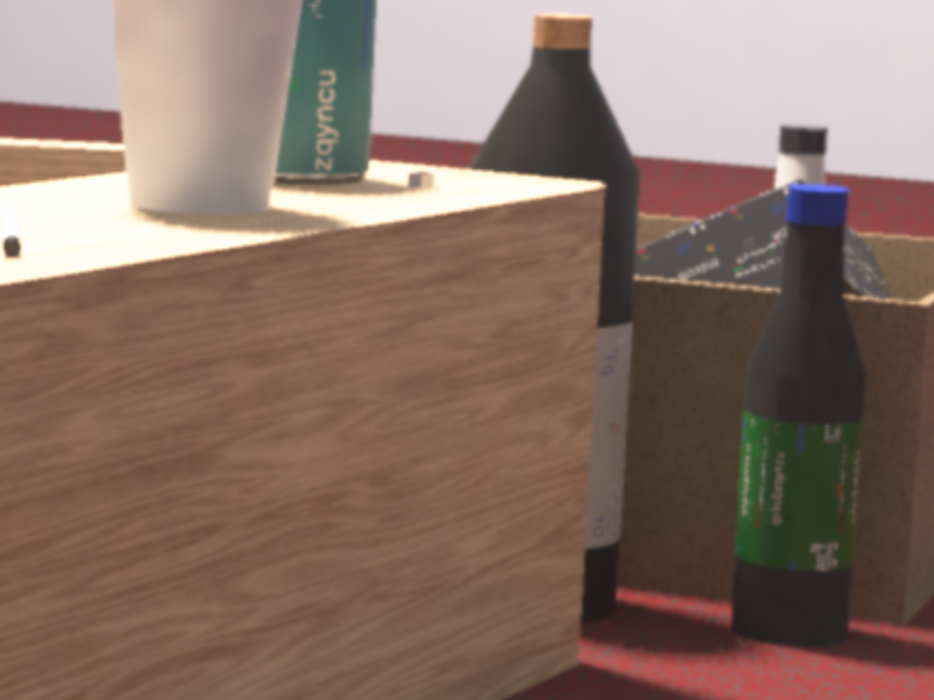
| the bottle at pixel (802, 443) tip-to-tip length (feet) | 0.8 |
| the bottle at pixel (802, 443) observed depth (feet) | 5 |
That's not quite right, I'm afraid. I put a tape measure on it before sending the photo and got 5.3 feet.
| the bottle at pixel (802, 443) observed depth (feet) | 5.3 |
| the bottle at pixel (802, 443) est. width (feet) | 0.2 |
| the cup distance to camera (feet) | 4.4 |
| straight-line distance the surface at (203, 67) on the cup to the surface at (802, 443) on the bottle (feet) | 1.5 |
